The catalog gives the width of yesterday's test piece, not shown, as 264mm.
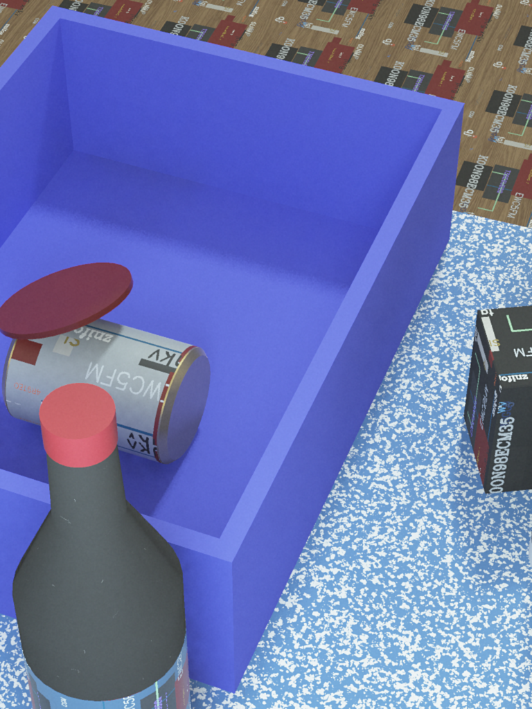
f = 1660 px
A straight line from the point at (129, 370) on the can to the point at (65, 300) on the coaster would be 62mm long.
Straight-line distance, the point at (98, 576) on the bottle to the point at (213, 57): 520mm.
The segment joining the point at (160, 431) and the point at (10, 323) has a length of 113mm.
